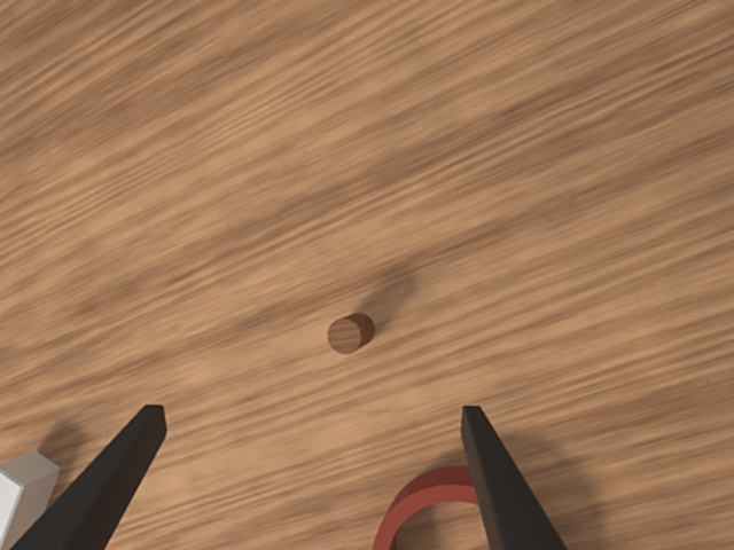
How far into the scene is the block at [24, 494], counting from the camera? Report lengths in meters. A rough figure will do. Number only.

0.33

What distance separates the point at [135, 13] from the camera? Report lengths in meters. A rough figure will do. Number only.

0.33

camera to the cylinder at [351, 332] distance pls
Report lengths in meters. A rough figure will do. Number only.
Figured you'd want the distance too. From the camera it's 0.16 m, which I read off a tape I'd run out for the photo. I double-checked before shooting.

0.16

